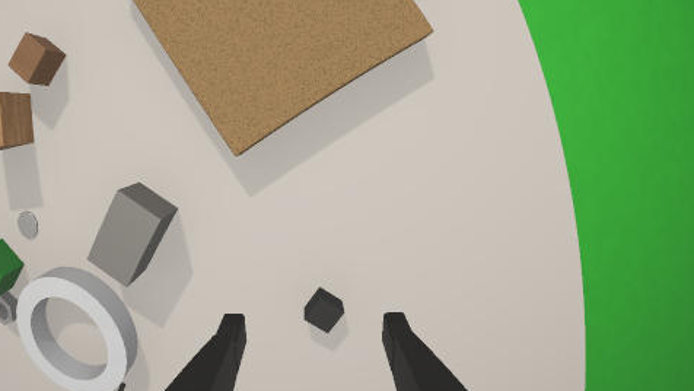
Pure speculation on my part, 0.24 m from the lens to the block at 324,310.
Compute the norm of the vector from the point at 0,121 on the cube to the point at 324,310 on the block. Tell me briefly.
Estimated: 0.26 m.
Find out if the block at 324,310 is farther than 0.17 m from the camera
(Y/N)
Y
